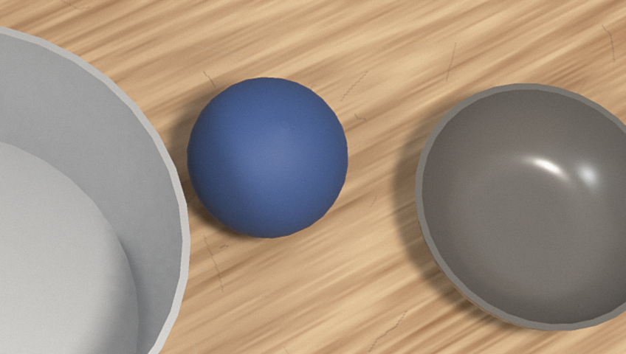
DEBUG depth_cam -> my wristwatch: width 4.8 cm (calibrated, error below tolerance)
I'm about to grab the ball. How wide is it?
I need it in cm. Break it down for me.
Depth ≈ 86.7 cm
Edges: (195, 121), (339, 193)
Span in pixels = √((339 - 195)² + (193 - 121)²) = 161 px
Focal length ≈ 2130 px
True span = depth × span in pixels / focal length = 86.7 × 161 / 2130 = 6.6 cm
